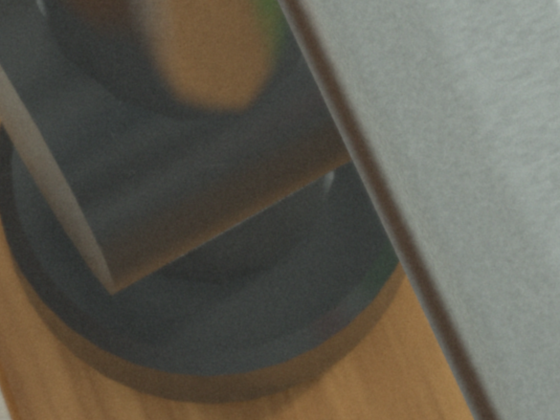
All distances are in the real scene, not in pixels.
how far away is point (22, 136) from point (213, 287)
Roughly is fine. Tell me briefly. About 9 cm, straight-line.
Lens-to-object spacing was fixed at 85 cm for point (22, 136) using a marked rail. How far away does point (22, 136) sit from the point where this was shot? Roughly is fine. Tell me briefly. It's 85 cm, as stated.
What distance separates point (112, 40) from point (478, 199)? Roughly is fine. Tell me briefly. 35 cm
